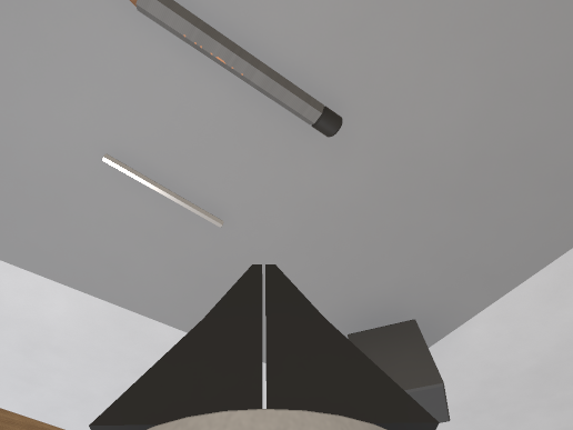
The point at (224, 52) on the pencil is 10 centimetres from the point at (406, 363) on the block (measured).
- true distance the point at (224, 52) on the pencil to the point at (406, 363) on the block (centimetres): 10
